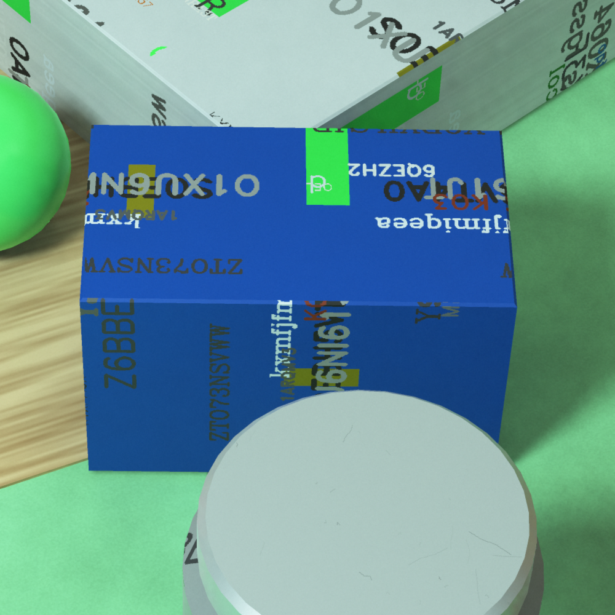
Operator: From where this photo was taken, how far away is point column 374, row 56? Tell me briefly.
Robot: Close to 31.3 inches.
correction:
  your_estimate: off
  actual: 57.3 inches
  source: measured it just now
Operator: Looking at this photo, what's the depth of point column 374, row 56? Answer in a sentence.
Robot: That's 57.3 inches.
